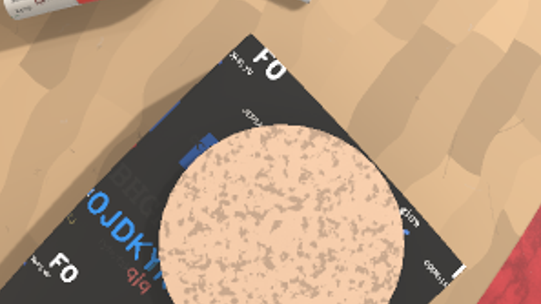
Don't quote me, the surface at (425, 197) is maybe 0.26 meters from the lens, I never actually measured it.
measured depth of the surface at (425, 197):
0.21 meters
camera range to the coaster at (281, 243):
0.18 meters
